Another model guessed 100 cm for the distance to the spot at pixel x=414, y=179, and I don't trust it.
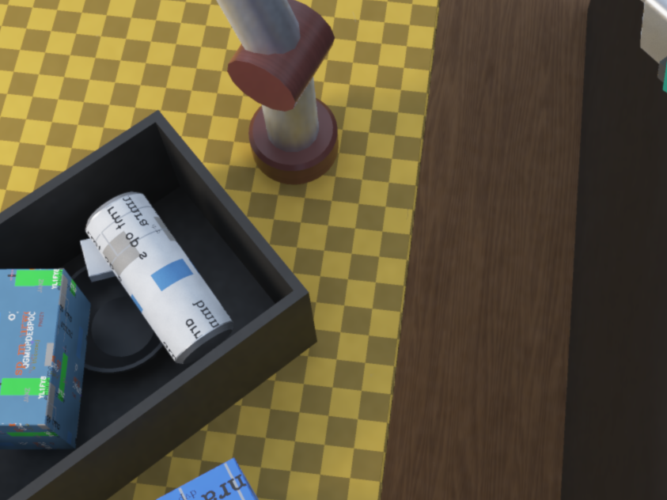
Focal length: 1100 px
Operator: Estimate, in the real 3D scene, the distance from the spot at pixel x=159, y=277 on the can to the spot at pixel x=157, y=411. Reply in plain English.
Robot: Between the spot at pixel x=159, y=277 on the can and the spot at pixel x=157, y=411, the distance is 10 cm.
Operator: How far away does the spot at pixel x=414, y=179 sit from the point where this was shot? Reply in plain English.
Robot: The range from the camera to the spot at pixel x=414, y=179 is 99 cm.
